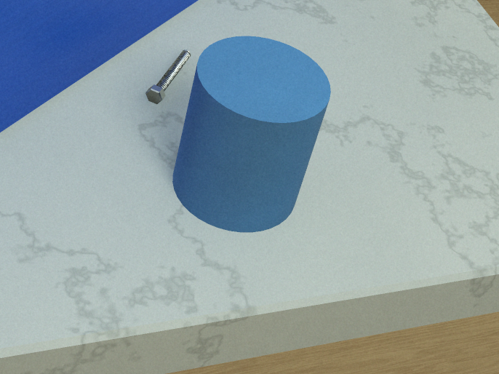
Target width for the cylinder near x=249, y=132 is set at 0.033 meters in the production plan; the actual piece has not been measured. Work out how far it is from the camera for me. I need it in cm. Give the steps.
True size ~ 4.4 cm
Edge pixels: (185, 118), (312, 150)
Apparent size = sqrt((312 - 185)**2 + (150 - 118)**2) = 131 px
Focal length ~ 1090 px
Depth = focal length * true size / apparent size = 1090 * 4.4 / 131 = 36.6 cm
